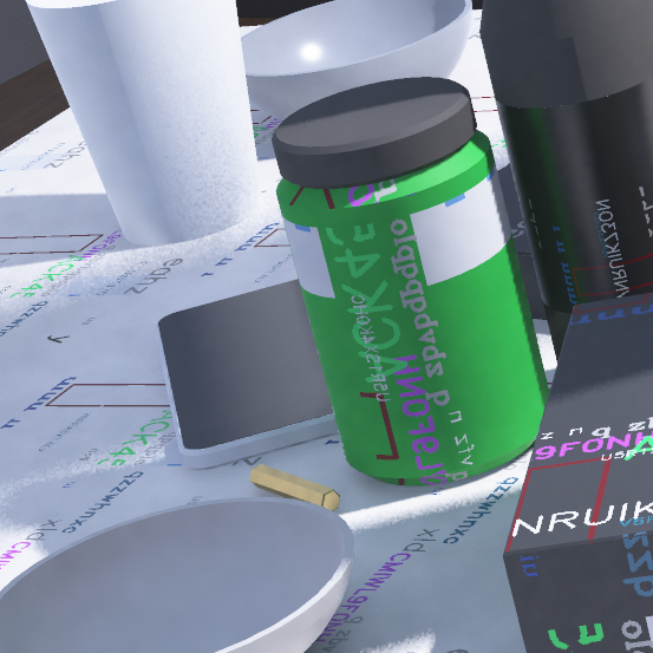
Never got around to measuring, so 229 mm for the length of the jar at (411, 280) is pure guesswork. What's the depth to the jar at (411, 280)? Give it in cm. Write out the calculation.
Actual size: about 13.7 cm
Opposite edges: (362, 85), (460, 478)
Apparent size = sqrt((460 - 362)^2 + (478 - 85)^2) = 405 px
Focal length: about 3170 px
Depth = focal length * actual size / apparent size = 3170 * 13.7 / 405 = 107.2 cm
